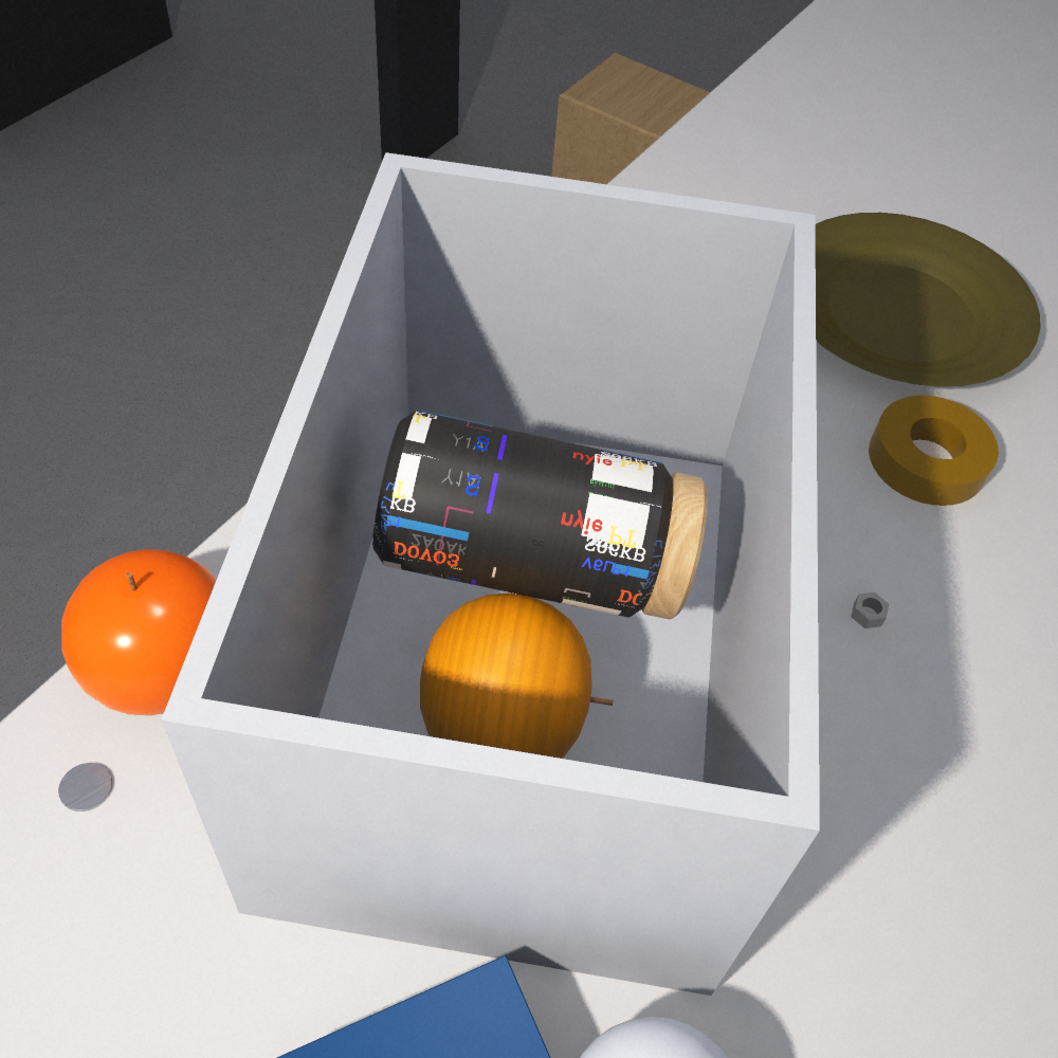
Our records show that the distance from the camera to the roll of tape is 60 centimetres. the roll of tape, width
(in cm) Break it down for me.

Depth ≈ 60.0 cm (from the question)
Edges: (878, 423), (987, 477)
Apparent size = √((987 − 878)² + (477 − 423)²) = 122 px
Focal length ≈ 1140 px
Physical size = depth × apparent size ÷ focal length = 60.0 × 122 ÷ 1140 = 6.4 cm
